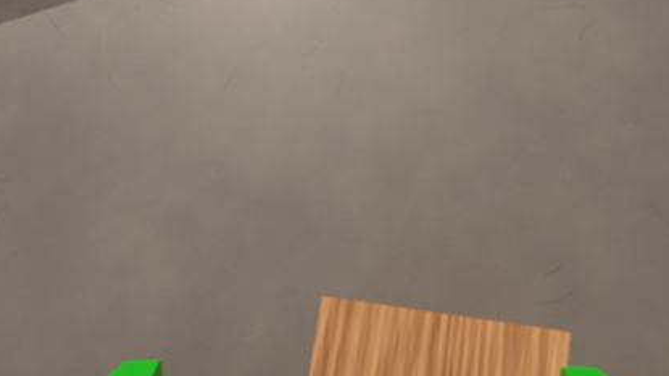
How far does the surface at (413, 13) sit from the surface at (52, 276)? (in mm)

159 millimeters

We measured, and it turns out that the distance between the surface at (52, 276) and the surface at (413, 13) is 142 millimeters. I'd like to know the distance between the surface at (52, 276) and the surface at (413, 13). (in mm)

142 millimeters

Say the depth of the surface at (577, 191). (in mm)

224 millimeters

